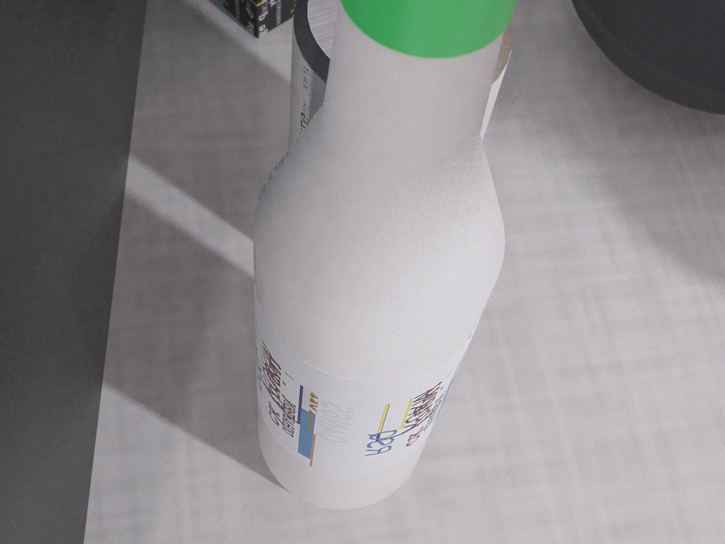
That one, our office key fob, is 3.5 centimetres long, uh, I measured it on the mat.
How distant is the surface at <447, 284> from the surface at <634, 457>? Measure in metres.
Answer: about 0.178 metres
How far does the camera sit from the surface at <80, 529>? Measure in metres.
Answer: about 0.314 metres
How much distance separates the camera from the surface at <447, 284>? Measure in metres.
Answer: about 0.207 metres
